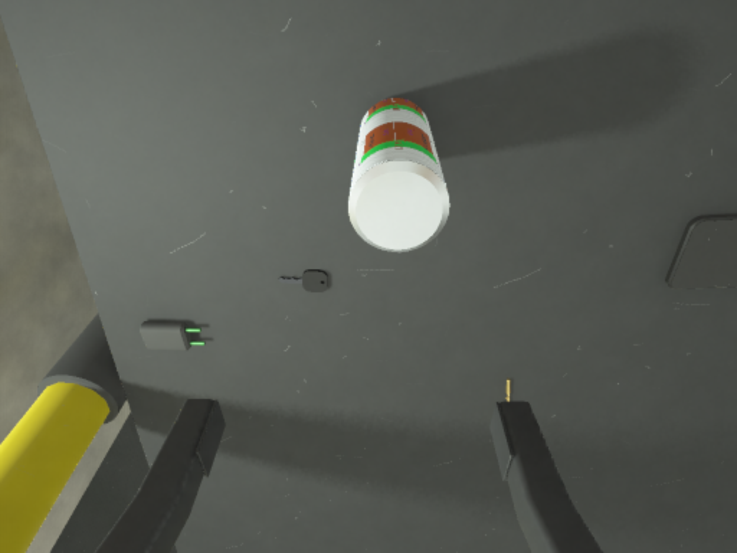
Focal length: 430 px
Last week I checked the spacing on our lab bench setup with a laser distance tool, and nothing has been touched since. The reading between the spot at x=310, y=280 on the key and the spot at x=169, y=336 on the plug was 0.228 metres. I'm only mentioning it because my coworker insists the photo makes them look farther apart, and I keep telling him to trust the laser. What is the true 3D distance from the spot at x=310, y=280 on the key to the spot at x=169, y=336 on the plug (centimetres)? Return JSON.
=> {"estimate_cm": 22.8}
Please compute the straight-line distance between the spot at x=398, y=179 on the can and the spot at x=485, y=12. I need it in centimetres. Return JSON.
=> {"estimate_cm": 22.1}
